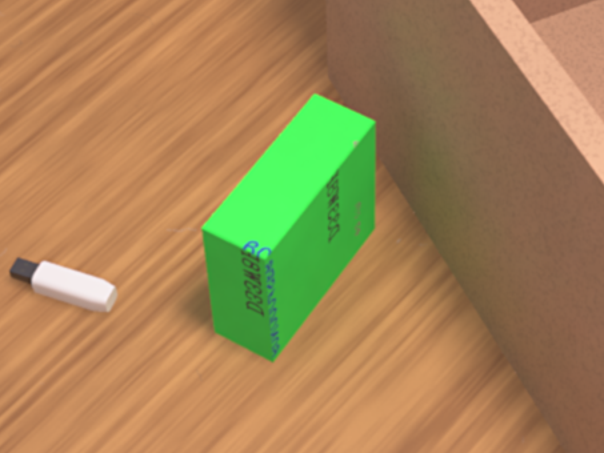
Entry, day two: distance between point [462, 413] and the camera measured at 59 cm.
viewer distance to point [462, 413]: 59 cm
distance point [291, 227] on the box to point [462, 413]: 9.1 cm
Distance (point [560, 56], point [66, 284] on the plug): 21.9 cm
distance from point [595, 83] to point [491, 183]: 14.2 cm
